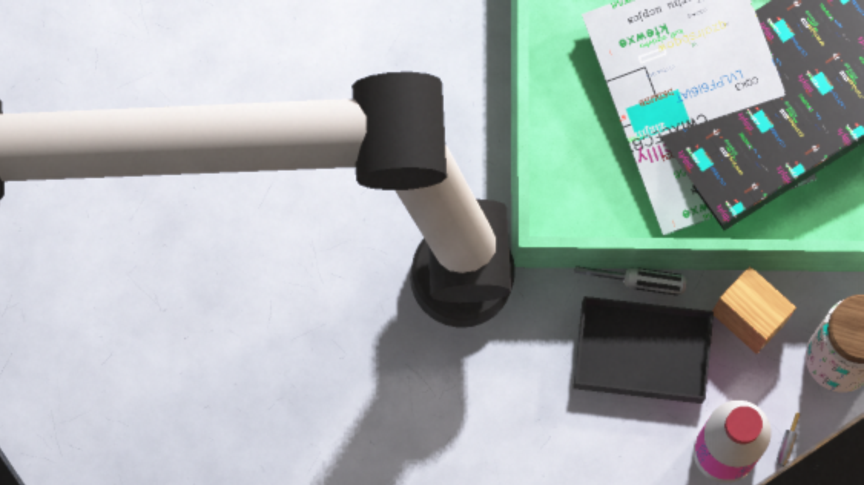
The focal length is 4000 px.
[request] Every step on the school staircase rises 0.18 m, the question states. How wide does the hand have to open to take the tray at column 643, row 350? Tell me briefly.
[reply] I'd estimate 0.08 m.
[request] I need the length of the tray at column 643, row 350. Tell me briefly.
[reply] around 0.11 m
